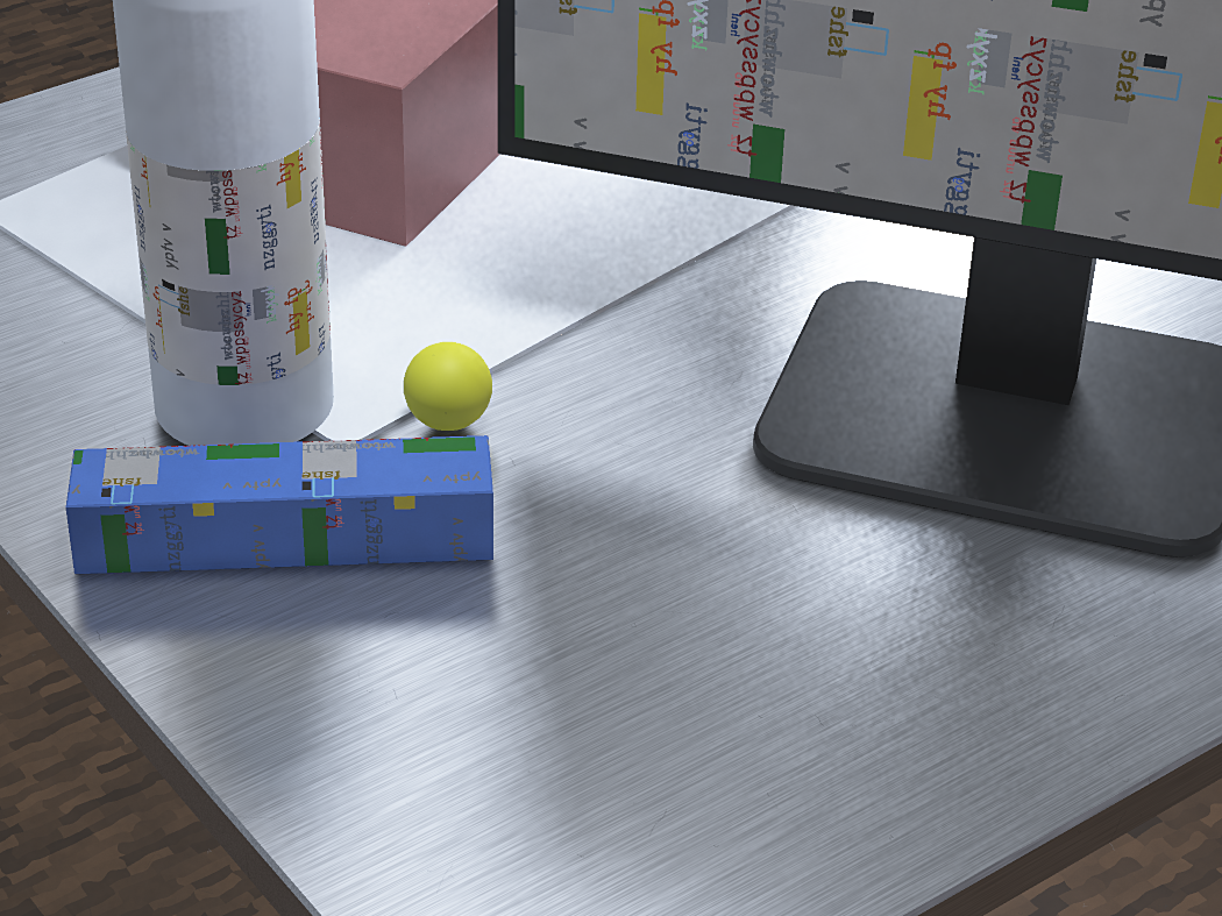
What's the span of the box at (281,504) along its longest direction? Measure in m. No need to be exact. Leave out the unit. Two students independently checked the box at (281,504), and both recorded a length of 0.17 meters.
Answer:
0.17
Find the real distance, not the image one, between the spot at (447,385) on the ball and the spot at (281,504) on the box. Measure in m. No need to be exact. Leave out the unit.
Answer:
0.1
